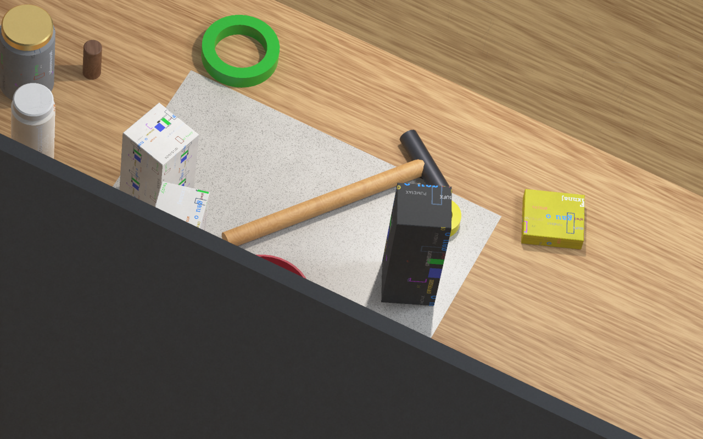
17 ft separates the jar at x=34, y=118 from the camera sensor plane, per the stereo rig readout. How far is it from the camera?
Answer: 17 ft.
